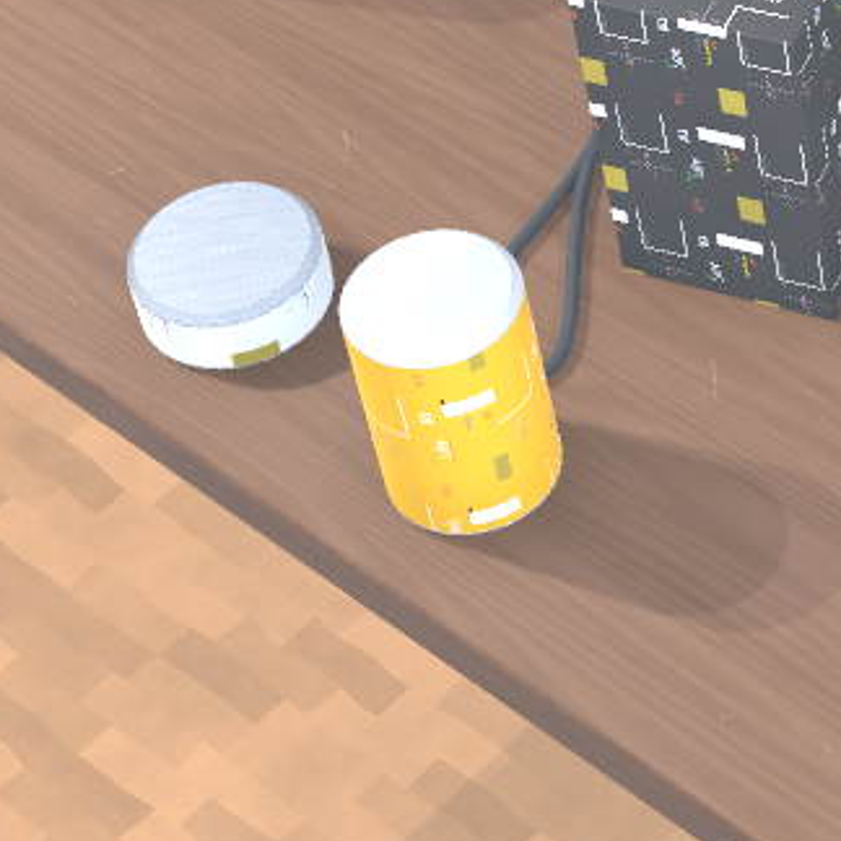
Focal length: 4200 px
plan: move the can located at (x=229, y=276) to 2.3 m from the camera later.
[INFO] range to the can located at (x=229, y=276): 1.8 m
